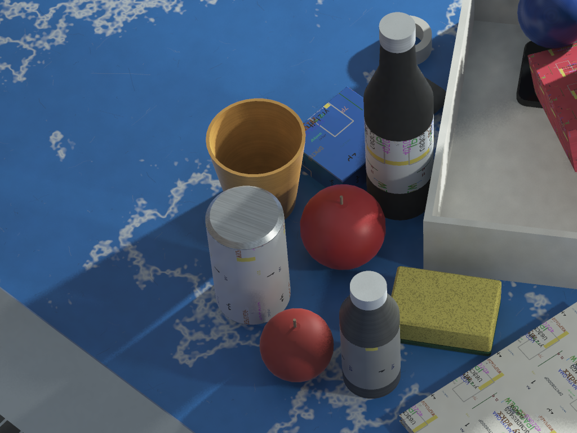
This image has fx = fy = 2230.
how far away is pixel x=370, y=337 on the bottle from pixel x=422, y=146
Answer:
around 20 centimetres
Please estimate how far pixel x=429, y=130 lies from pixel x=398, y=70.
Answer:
around 8 centimetres
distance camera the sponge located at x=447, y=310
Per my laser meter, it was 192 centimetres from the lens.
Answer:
192 centimetres
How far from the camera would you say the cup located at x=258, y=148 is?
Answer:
around 203 centimetres
